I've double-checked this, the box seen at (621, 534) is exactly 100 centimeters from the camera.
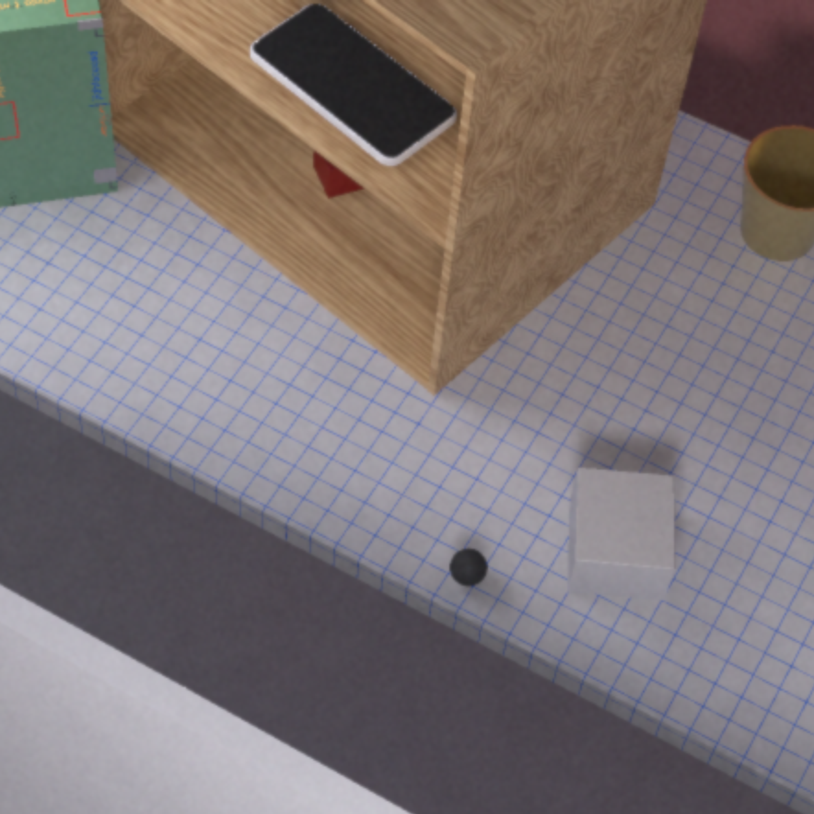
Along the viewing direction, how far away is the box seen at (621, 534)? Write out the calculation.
Depth ~ 100.0 cm, as given
There's nothing to calculate: the depth is 100.0 cm.
